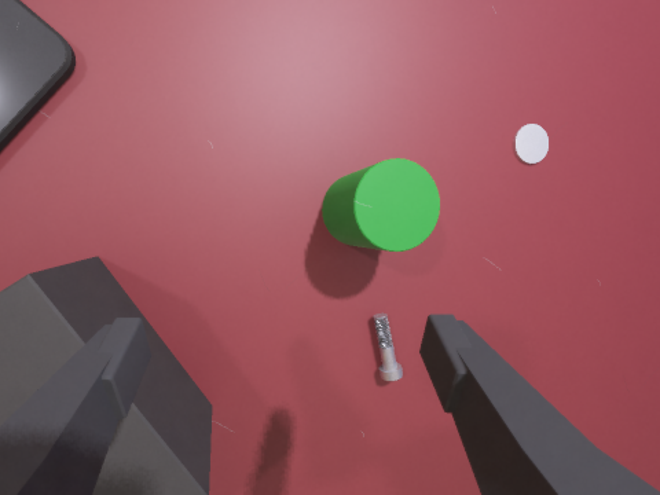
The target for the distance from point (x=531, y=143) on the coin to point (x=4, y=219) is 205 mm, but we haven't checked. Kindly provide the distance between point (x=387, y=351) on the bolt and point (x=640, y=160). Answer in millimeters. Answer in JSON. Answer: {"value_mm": 211}
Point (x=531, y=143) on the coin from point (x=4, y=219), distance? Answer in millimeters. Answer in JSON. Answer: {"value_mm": 285}
